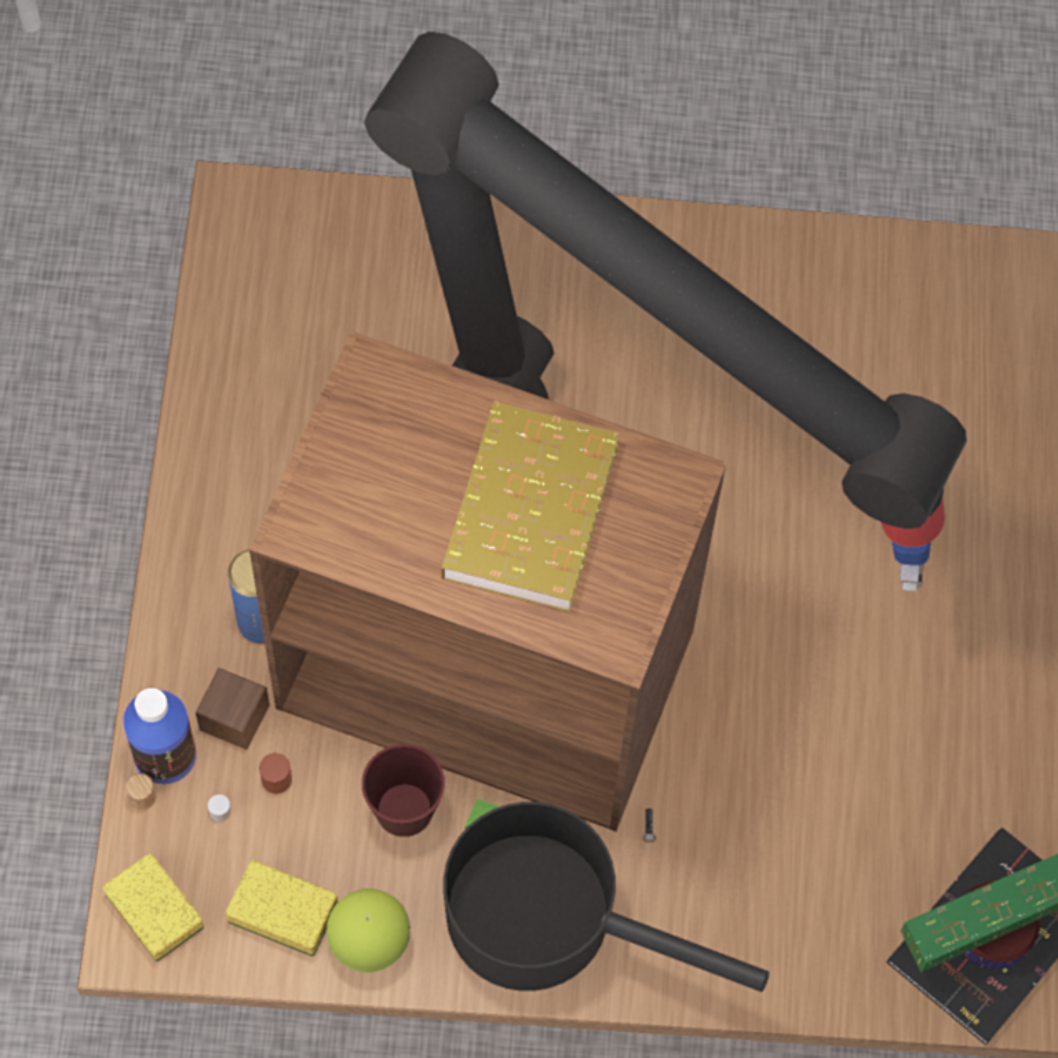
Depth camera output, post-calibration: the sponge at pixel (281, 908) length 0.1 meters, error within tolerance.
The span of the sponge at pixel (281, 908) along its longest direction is 0.1 meters.
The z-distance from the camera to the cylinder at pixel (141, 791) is 2.98 meters.
